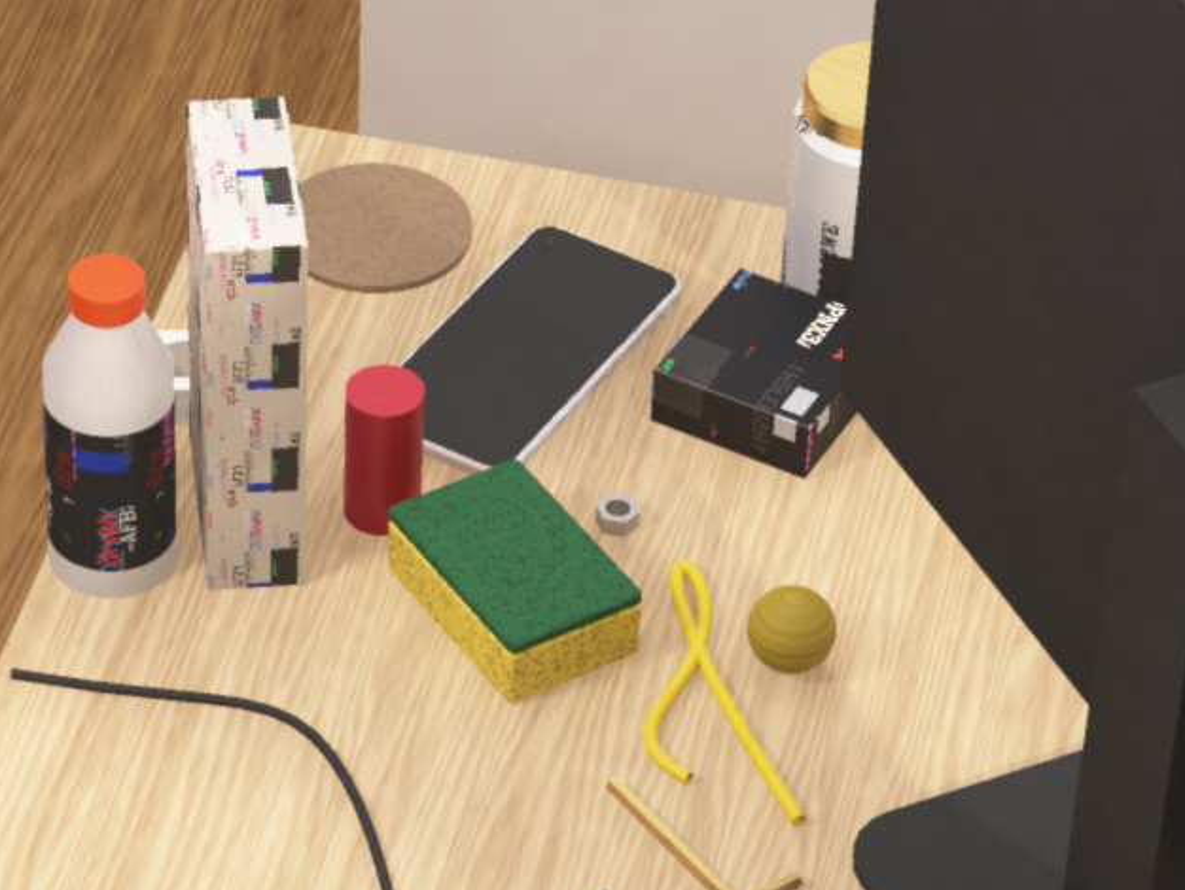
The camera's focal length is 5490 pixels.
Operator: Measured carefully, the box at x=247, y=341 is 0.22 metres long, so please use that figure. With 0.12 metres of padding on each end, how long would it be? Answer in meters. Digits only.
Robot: 0.46
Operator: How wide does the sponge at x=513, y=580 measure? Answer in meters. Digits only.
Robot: 0.08
